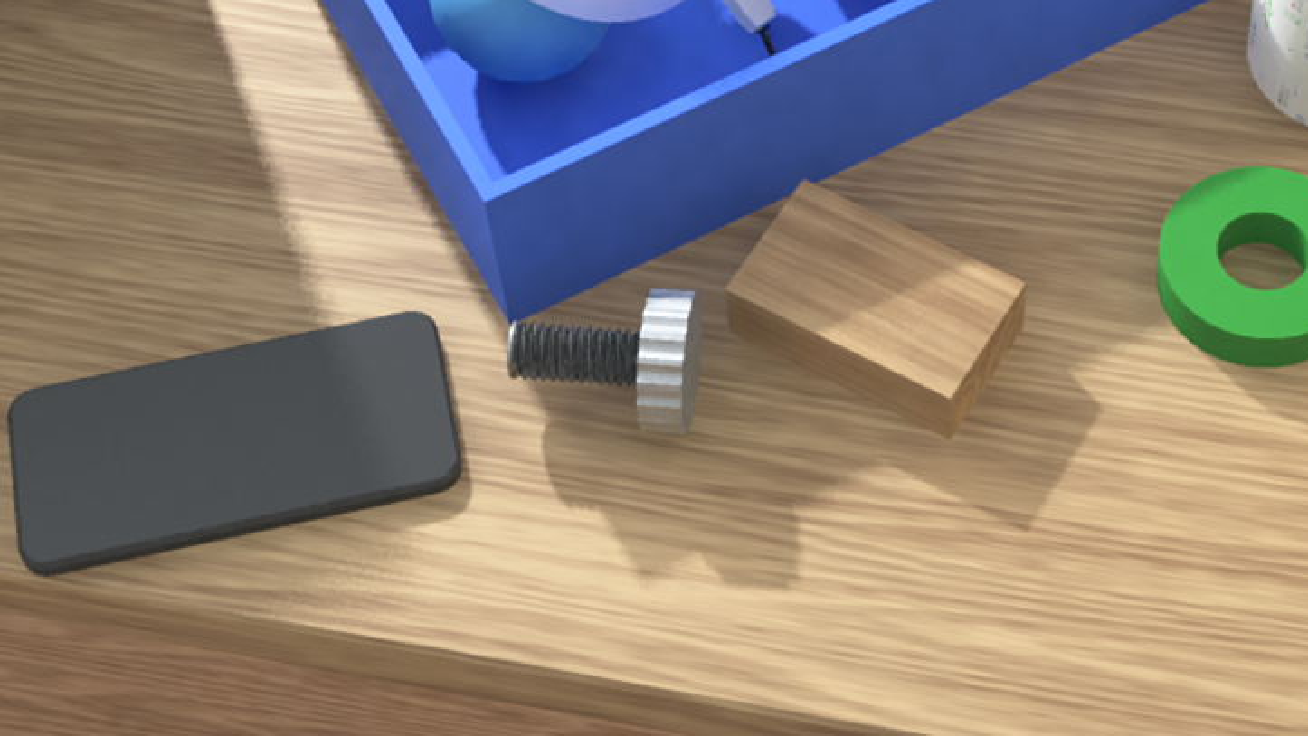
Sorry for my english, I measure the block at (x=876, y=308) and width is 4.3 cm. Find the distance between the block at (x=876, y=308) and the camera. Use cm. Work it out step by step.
True size = 4.3 cm (your figure)
Endpoints: (836, 384), (912, 230)
Size in pixels = √((912 - 836)² + (384 - 230)²) = 172 px
Focal length ≈ 3110 px
Distance = focal length × true size / size in pixels = 3110 × 4.3 / 172 = 77.8 cm
